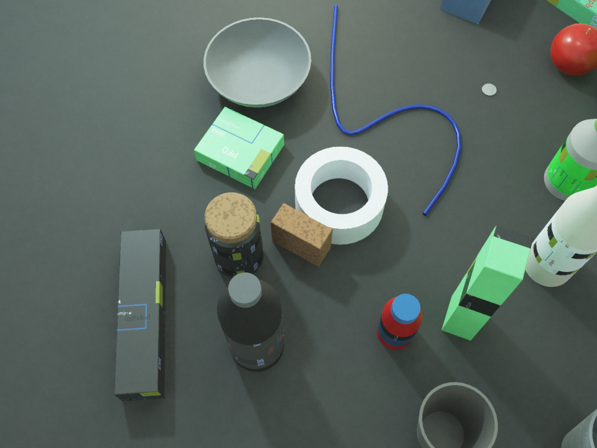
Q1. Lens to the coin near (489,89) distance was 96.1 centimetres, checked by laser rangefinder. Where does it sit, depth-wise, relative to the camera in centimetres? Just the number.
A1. 96.1

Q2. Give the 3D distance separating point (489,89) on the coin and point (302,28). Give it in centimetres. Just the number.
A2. 28.4

